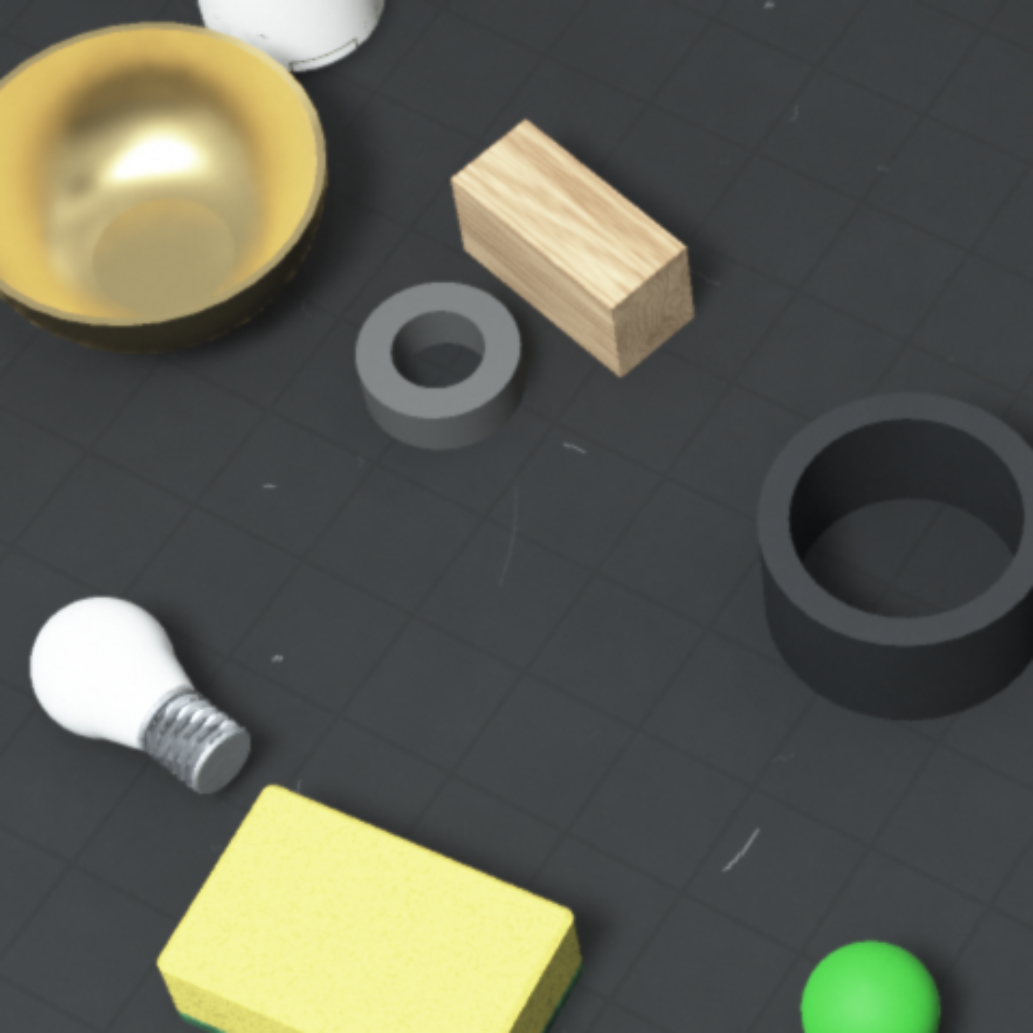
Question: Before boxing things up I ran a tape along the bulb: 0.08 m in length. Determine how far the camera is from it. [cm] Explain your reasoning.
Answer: True span = 8.0 cm (as stated)
Edges: (39, 636), (249, 741)
Span in pixels = sqrt((249 - 39)**2 + (741 - 636)**2) = 235 px
Focal length ~ 3870 px
Distance from the camera = focal length * true span / span in pixels = 3870 * 8.0 / 235 = 131.7 cm
